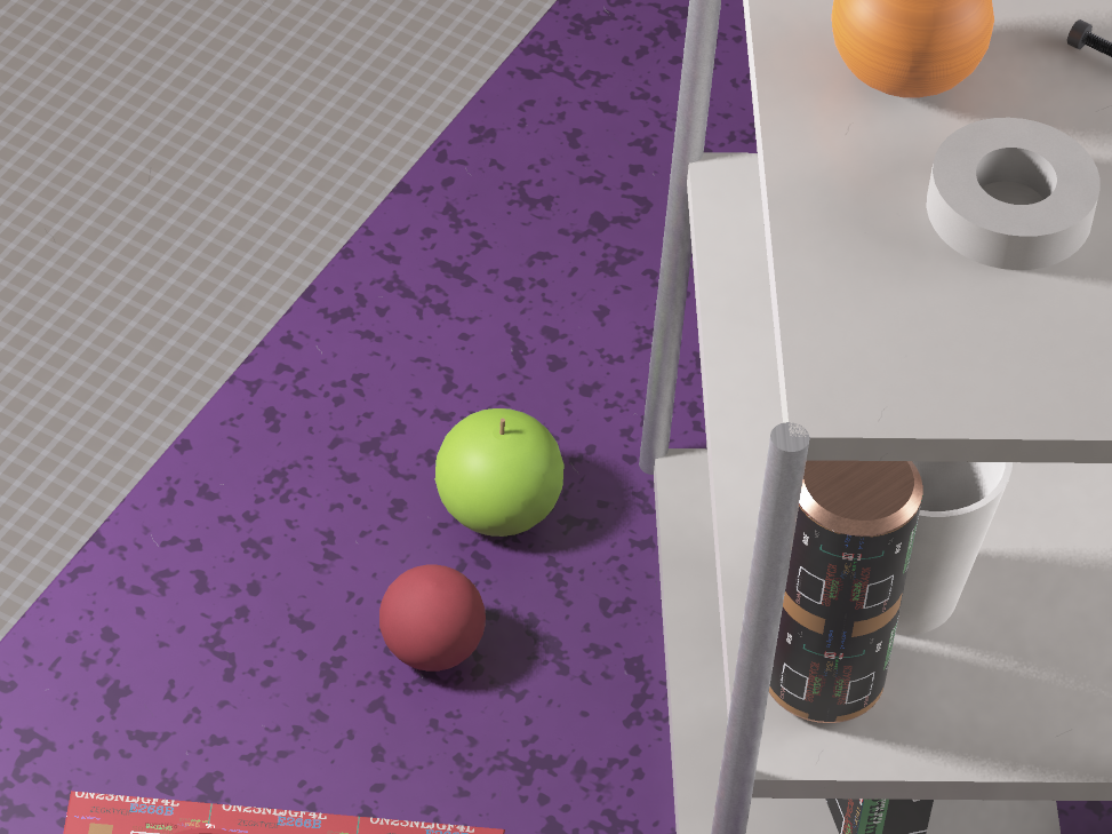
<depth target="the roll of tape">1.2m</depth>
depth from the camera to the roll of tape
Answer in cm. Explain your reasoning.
Distance from the camera = 120.0 cm (your figure)
No estimate is needed, so the answer is 120.0 cm.
